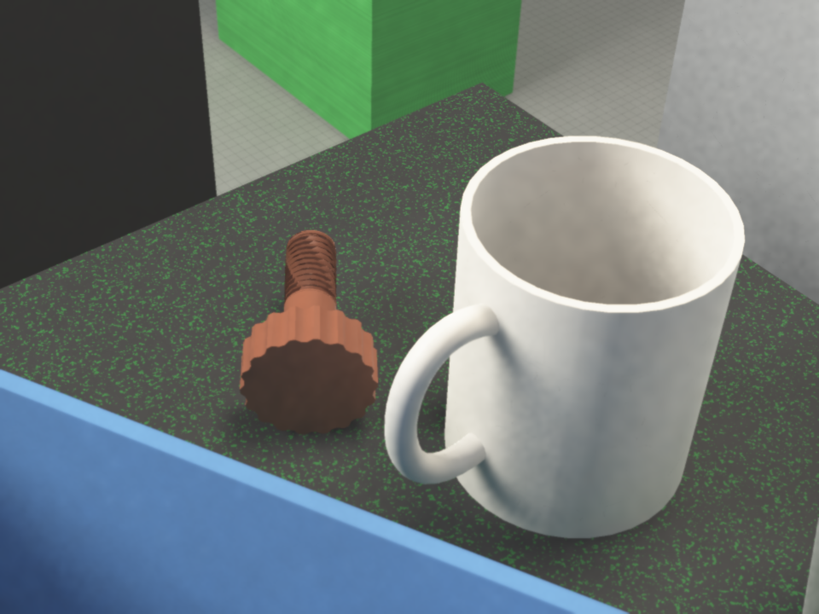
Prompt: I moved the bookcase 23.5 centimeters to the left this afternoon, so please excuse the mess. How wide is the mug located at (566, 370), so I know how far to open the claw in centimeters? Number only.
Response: 8.5

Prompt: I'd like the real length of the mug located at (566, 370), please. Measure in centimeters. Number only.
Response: 13.3

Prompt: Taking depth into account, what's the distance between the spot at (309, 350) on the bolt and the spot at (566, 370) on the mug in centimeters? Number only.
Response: 9.6

